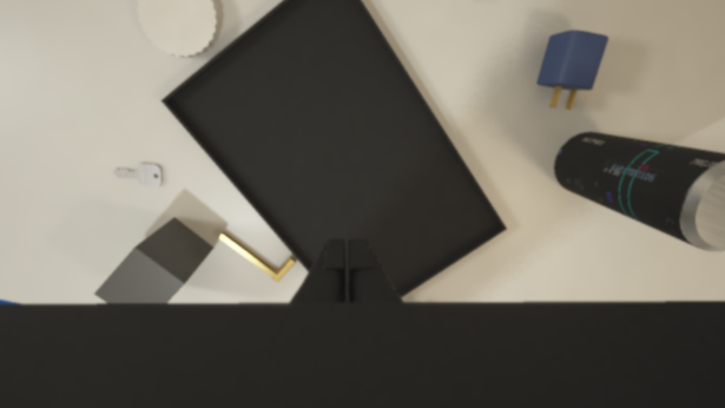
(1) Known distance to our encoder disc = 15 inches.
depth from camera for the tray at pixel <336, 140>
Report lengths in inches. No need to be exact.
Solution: Estimated at 12 inches.
